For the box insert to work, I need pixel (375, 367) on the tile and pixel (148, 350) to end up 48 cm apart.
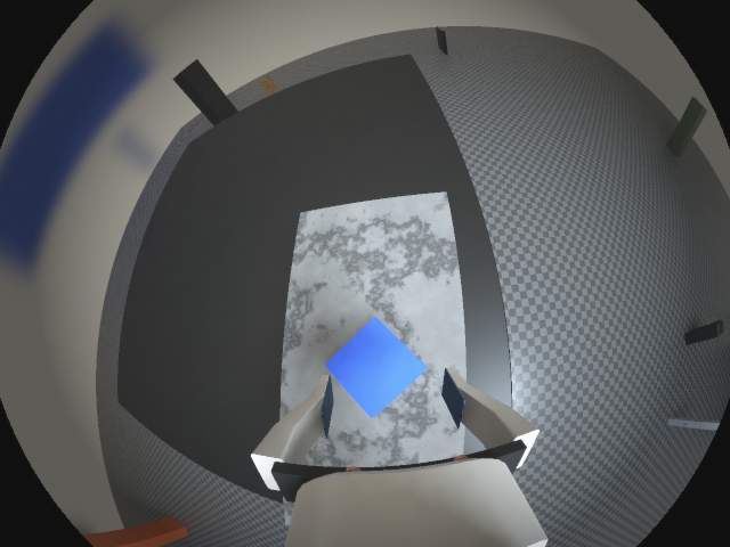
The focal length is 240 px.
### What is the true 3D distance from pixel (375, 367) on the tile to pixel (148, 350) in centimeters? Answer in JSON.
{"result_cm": 58.6}

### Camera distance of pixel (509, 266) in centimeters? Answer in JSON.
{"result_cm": 91.1}

